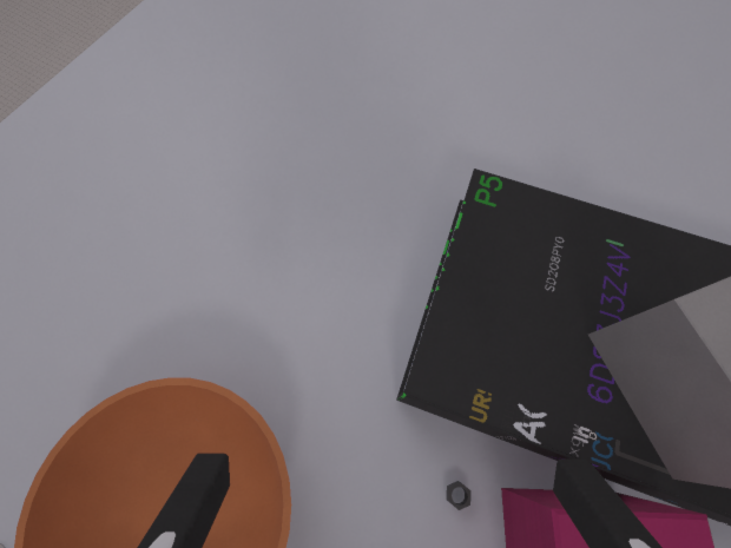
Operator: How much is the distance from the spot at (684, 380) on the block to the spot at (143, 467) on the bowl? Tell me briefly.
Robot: About 21.5cm.
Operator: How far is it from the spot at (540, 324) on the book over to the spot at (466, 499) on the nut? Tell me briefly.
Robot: My estimate is 8.3cm.
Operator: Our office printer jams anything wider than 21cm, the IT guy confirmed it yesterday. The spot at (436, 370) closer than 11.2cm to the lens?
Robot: No
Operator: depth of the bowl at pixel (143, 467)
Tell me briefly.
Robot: About 17.4cm from the camera.
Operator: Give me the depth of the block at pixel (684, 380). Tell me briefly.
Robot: Estimated at 13.1cm.
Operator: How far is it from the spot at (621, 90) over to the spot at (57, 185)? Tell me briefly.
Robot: I'd say 36cm.
